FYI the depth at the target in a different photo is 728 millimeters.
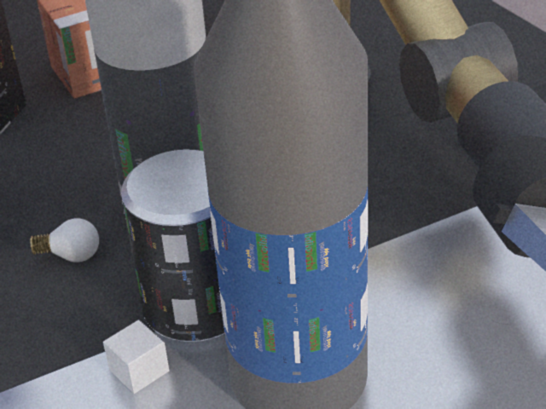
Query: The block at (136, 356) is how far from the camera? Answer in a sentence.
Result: In camera coordinates, the block at (136, 356) has a depth of 675 millimeters.
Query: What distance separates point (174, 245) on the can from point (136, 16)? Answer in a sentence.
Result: Going straight from point (174, 245) on the can to point (136, 16) covers 147 millimeters.
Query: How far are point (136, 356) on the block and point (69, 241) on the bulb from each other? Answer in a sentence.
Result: The vector from point (136, 356) on the block to point (69, 241) on the bulb has a length of 131 millimeters.
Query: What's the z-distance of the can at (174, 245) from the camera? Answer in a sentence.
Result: The z-distance from the camera to the can at (174, 245) is 661 millimeters.
